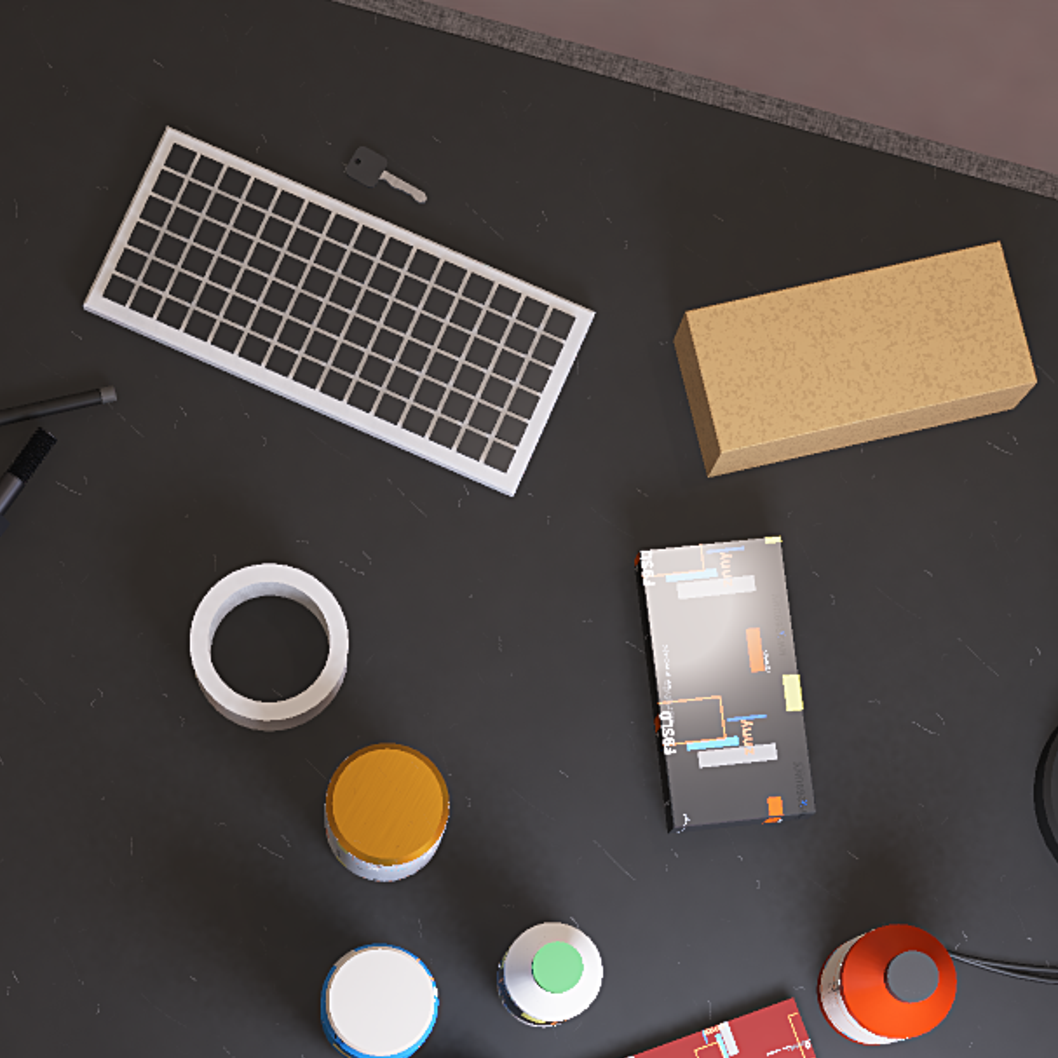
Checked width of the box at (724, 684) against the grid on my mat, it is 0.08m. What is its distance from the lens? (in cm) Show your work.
Real size ≈ 8.0 cm, as given
Edge pixels: (650, 693), (797, 675)
Size in the image = sqrt((797 - 650)^2 + (693 - 675)^2) = 148 px
Focal length ≈ 3250 px
Depth = focal length * real size / size in the image = 3250 * 8.0 / 148 = 175.7 cm
